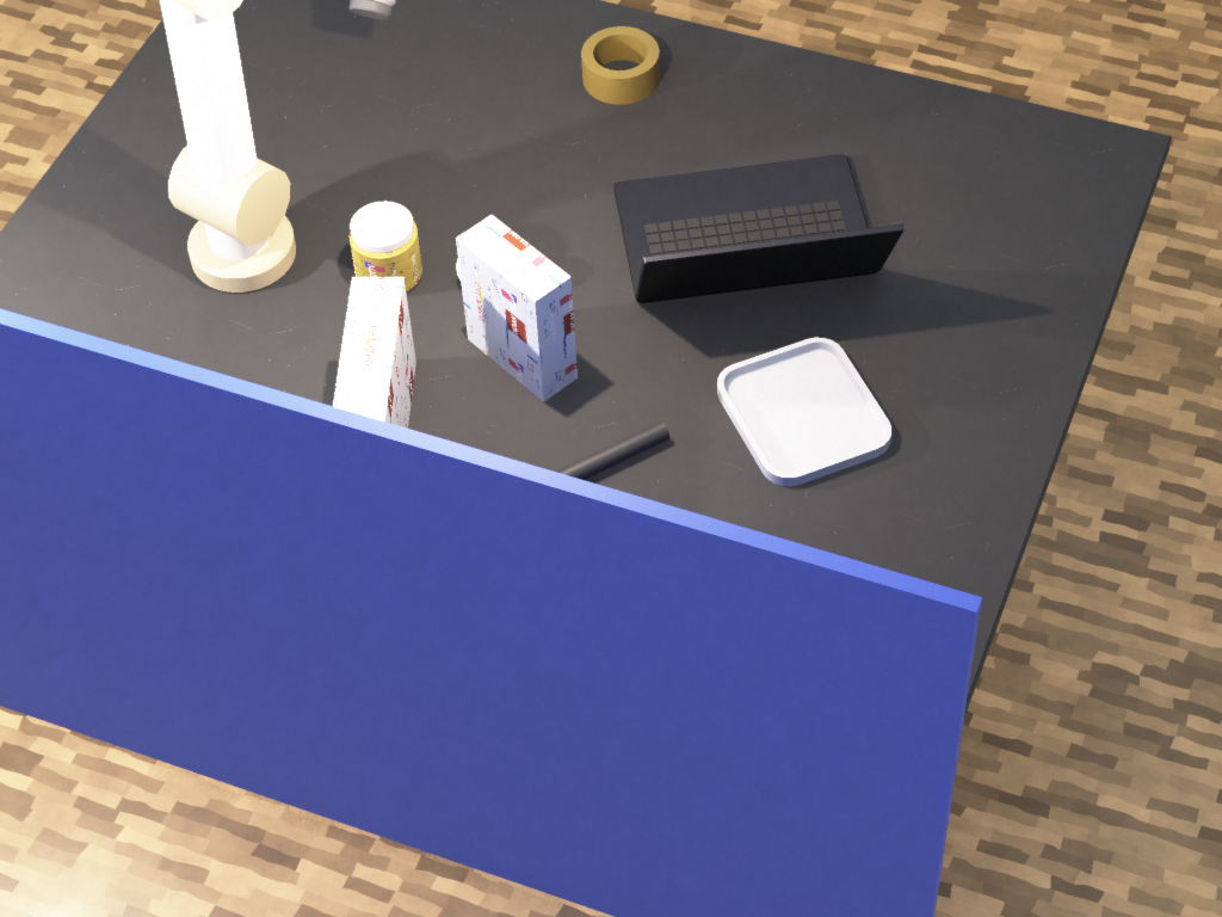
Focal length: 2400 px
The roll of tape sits 3.3 m from the camera.
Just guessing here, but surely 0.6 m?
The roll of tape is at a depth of 3.3 m.
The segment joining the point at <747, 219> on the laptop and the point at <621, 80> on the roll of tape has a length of 0.3 m.
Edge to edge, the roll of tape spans 0.1 m.
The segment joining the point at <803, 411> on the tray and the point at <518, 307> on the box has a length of 0.4 m.
